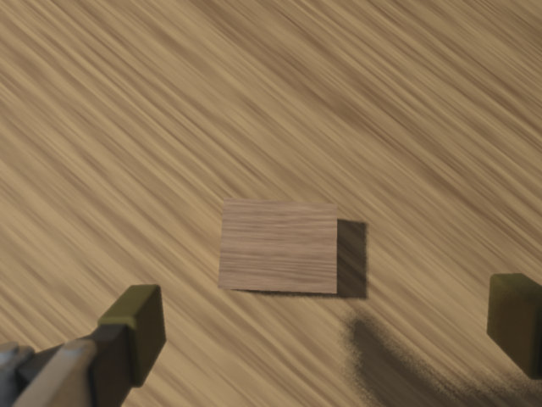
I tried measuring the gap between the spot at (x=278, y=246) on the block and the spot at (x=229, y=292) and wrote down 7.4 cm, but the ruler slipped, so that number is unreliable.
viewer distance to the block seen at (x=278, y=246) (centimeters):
23.4
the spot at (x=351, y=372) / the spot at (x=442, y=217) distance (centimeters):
12.7
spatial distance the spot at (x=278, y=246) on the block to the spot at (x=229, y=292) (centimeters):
5.8
